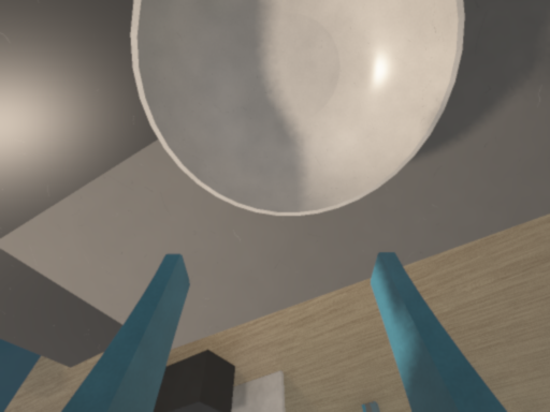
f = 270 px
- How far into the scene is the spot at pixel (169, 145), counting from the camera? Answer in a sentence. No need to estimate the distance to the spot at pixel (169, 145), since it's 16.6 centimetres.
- The depth at the spot at pixel (169, 145) is 16.6 centimetres.
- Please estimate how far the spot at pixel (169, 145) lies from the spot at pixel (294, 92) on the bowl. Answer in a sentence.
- Between the spot at pixel (294, 92) on the bowl and the spot at pixel (169, 145), the distance is 9.6 centimetres.
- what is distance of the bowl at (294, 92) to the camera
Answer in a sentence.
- Relative to the camera, the bowl at (294, 92) sits at a depth of 19.7 centimetres.
